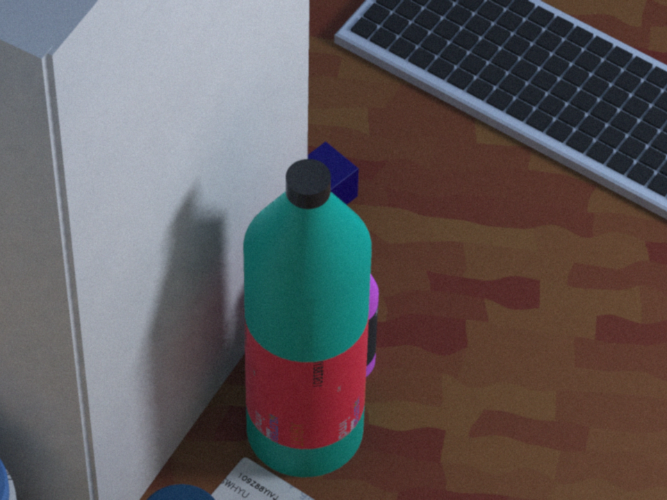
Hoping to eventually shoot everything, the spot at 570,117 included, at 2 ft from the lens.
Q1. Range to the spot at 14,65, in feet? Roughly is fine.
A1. 5 ft

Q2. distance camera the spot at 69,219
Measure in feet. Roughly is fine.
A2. 6 ft

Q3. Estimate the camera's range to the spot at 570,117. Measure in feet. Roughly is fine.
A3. 7 ft

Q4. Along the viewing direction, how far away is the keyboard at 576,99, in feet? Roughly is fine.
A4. 7 ft

